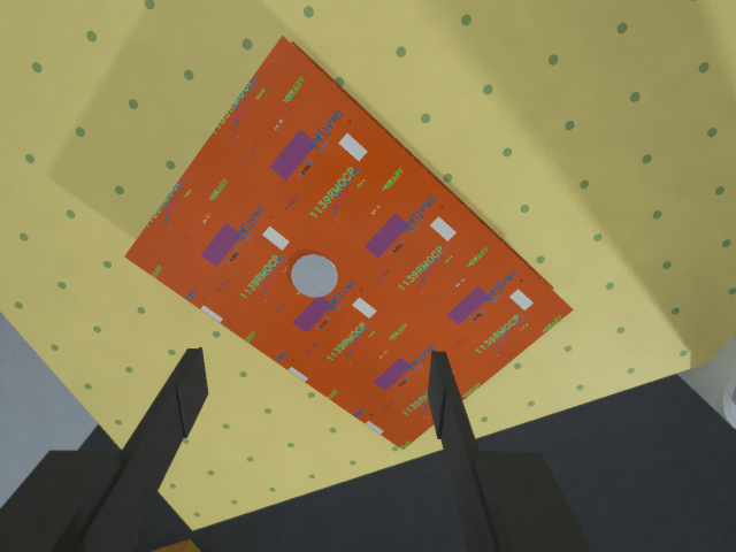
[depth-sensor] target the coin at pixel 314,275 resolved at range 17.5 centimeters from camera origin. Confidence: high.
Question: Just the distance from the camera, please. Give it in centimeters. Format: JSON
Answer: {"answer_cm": 17.5}

